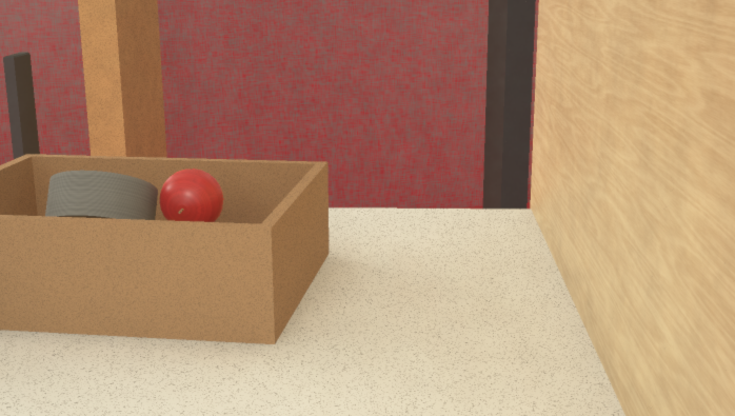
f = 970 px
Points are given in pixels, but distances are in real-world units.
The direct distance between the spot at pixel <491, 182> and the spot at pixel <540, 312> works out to 176 centimeters.
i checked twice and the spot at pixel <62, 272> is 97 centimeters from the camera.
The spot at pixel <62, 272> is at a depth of 97 centimeters.
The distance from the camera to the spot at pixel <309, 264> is 112 centimeters.
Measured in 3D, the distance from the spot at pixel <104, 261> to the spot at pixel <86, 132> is 303 centimeters.
